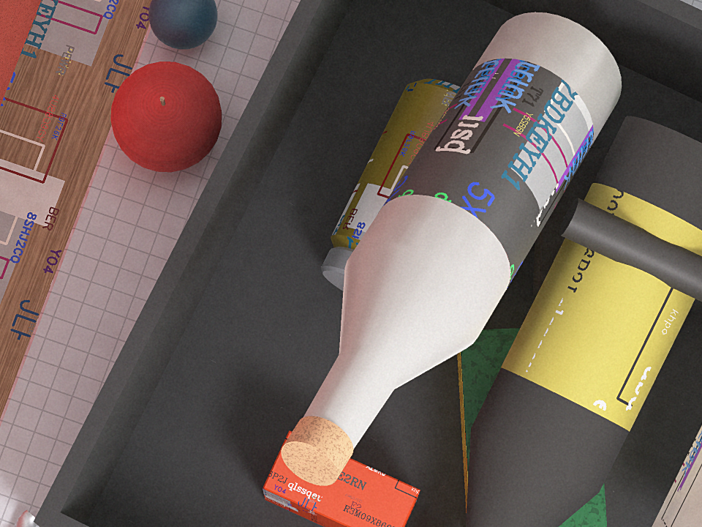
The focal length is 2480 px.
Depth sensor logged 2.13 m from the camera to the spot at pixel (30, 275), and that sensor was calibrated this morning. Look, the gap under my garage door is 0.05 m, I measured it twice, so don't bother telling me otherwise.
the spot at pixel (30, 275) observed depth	2.13 m.
